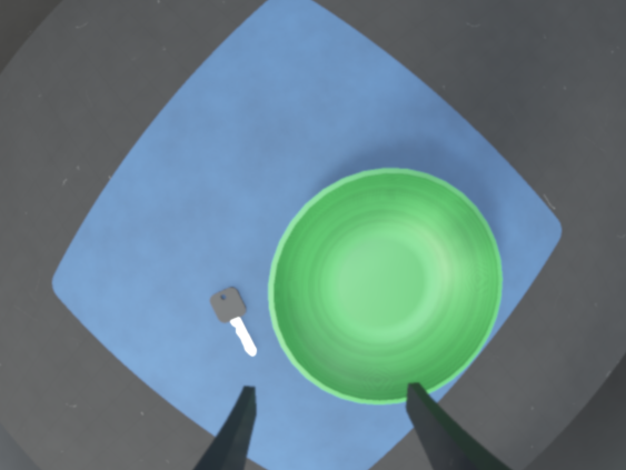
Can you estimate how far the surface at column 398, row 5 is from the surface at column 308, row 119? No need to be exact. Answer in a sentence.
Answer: As the crow flies, the surface at column 308, row 119 to the surface at column 398, row 5 is 0.13 m.
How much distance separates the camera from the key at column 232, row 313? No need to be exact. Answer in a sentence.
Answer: The z-distance from the camera to the key at column 232, row 313 is 0.24 m.
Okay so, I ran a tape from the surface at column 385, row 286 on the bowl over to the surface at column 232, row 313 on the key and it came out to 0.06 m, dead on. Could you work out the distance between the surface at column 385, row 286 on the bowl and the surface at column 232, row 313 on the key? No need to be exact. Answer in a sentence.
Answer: Taking depth into account, the surface at column 385, row 286 on the bowl and the surface at column 232, row 313 on the key are 0.06 m apart.
